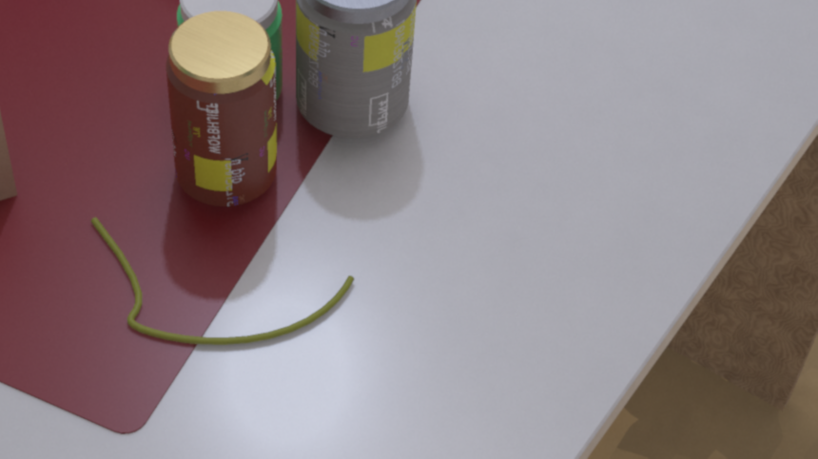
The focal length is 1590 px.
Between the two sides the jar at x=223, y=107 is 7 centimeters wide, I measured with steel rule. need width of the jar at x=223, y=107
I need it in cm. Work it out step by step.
Actual span = 7.0 cm (from the question)
There's nothing to calculate: the width is 7.0 cm.
